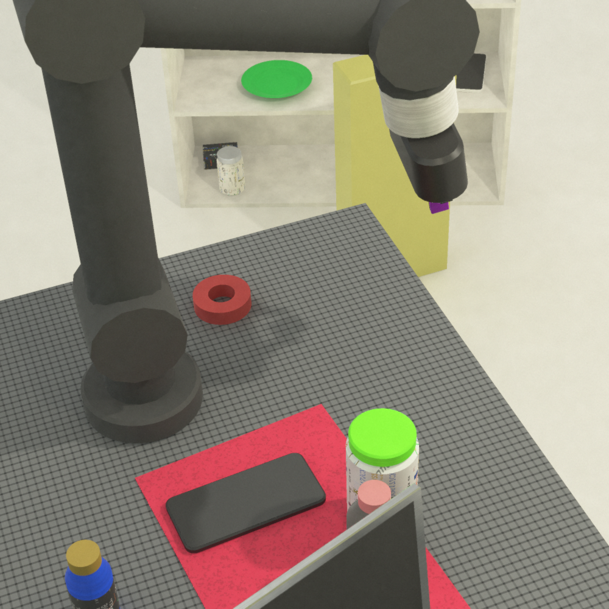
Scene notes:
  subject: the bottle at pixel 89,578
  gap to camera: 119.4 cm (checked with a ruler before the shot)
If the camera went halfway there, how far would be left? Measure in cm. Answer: Going by the figure you gave, it's 59.7 cm.
